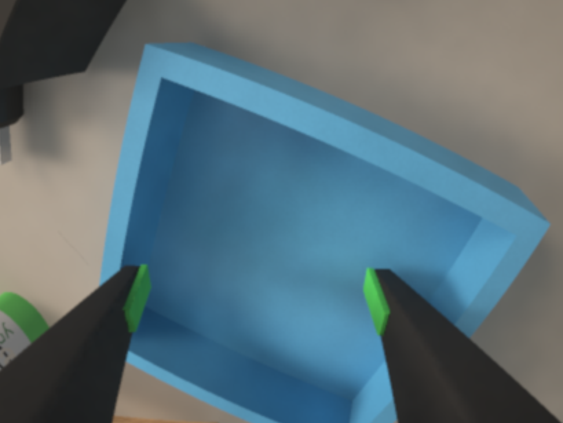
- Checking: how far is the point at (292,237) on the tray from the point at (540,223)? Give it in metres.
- 0.072 m
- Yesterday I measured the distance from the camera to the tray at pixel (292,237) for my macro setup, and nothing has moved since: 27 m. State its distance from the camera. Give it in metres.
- I think there's been a mix-up: it looks like 0.126 m, not 27 m.
